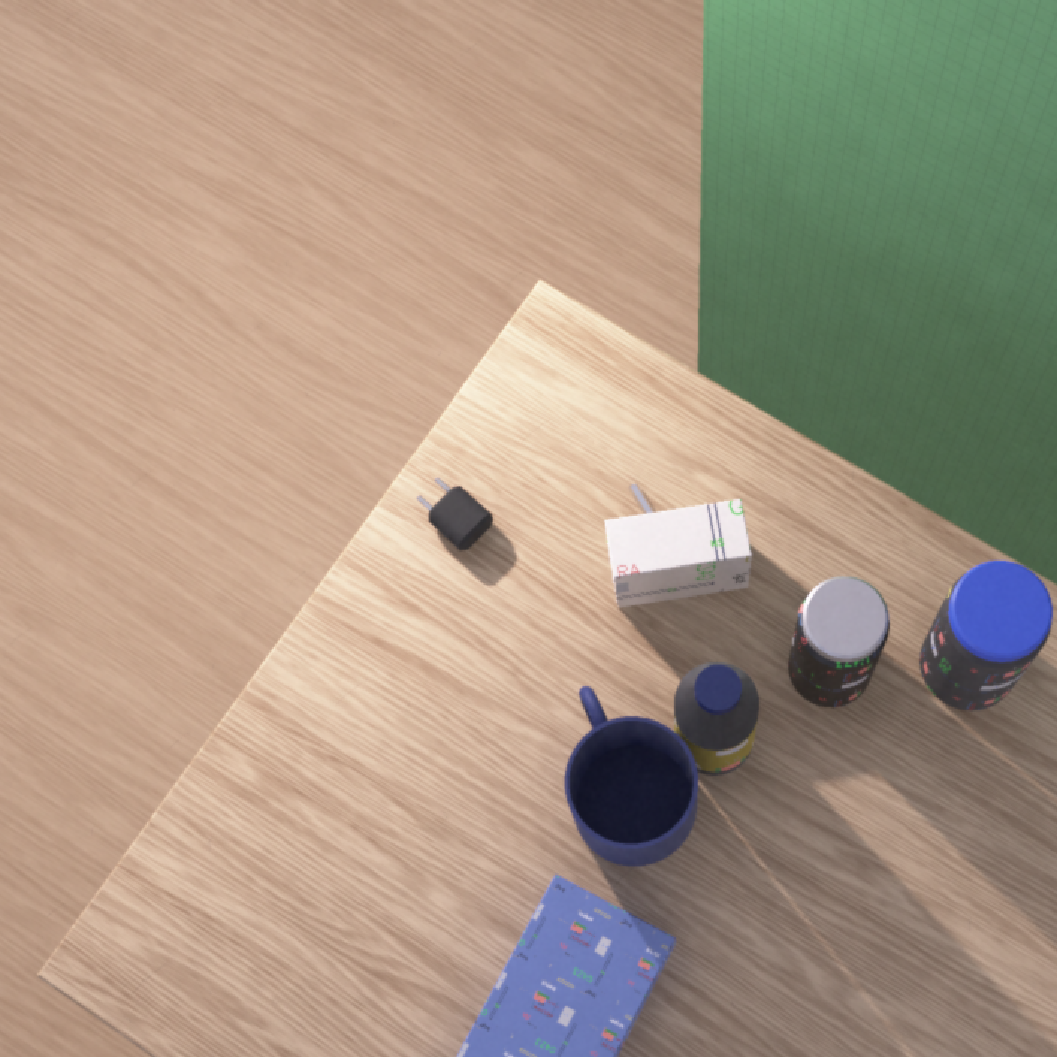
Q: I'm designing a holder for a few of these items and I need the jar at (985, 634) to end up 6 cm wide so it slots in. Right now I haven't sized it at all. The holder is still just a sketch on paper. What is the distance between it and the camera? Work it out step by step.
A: Actual span ≈ 6.8 cm
Edges: (938, 612), (1032, 659)
Apparent span = sqrt((1032 - 938)^2 + (659 - 612)^2) = 105 px
Focal length ≈ 1860 px
Depth = focal length * actual span / apparent span = 1860 * 6.8 / 105 = 120.5 cm
